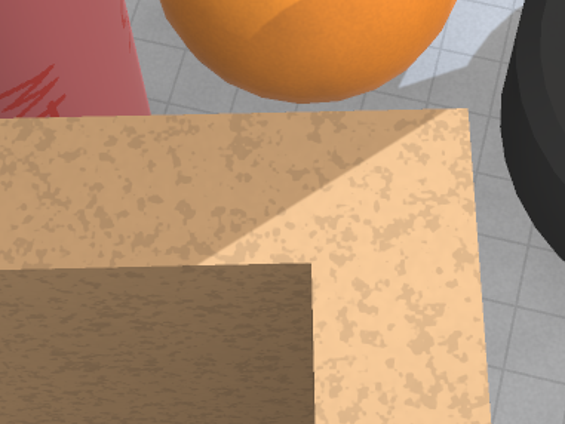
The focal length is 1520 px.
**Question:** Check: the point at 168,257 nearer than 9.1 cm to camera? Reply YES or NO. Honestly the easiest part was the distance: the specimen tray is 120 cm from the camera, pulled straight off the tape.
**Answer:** NO

